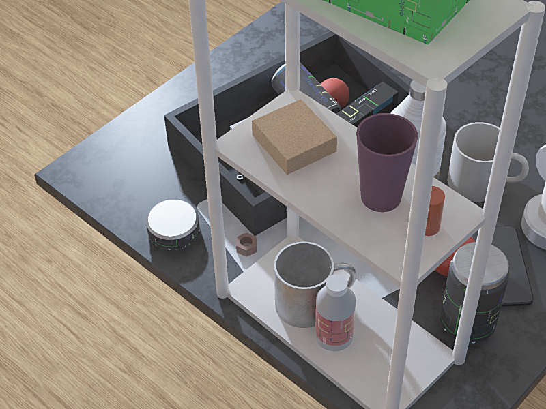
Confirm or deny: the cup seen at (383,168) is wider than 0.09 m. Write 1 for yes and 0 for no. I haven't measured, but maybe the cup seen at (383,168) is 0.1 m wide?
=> 0.
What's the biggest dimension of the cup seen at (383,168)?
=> around 0.12 m
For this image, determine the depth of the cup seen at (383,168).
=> I'd say 1.21 m.
